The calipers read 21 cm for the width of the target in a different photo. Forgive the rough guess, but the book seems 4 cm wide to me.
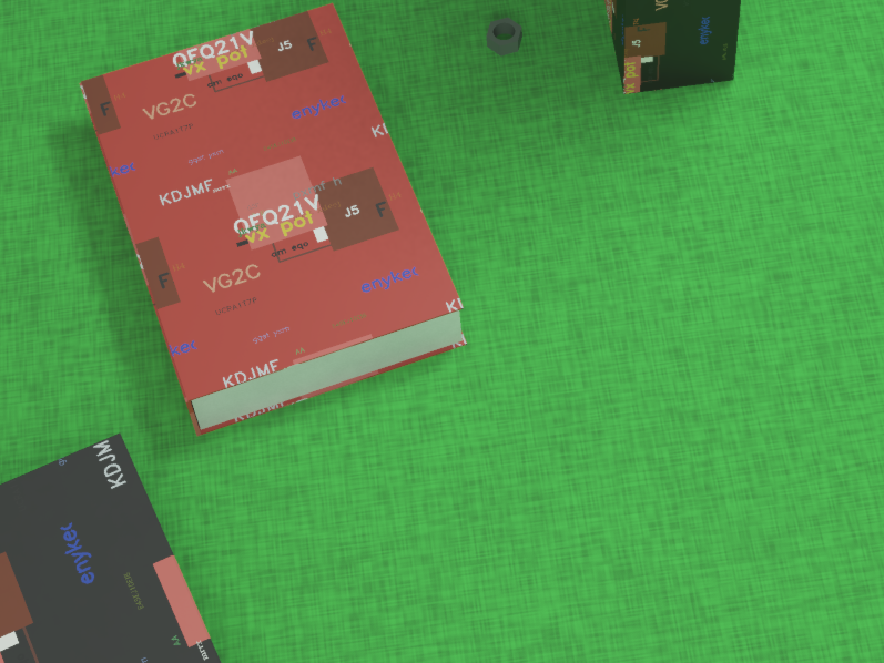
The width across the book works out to 13 cm.
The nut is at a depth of 107 cm.
